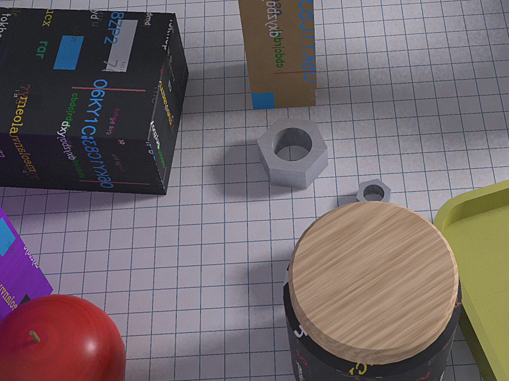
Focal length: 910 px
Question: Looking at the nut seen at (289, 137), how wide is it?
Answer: 1.7 in.

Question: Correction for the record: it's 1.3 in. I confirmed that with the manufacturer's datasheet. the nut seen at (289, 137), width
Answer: 1.3 in.

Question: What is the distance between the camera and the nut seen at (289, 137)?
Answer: 17.8 in.

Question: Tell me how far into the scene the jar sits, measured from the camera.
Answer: 12.5 in.

